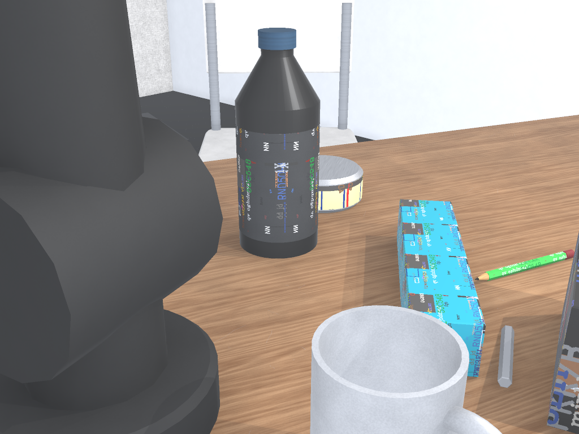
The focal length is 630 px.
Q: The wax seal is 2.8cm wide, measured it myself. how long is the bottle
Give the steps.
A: Depth ≈ 50.7 cm
Edges: (277, 27), (277, 258)
Size in the image = 258 - 27 = 231 px
Actual size = depth * size in the image / focal length = 50.7 * 231 / 630 = 18.6 cm
